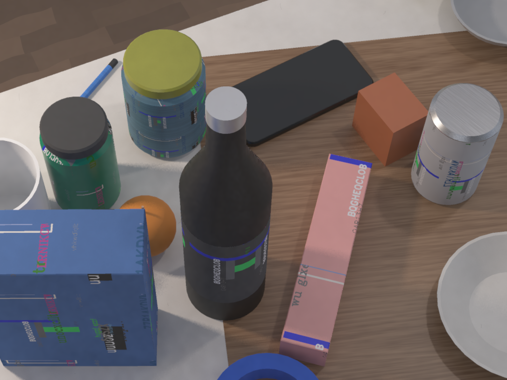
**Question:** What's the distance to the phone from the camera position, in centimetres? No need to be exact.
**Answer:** 112 cm

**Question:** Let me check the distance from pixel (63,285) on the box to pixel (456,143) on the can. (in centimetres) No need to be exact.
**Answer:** 38 cm

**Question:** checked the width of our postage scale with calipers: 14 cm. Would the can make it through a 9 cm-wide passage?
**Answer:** yes

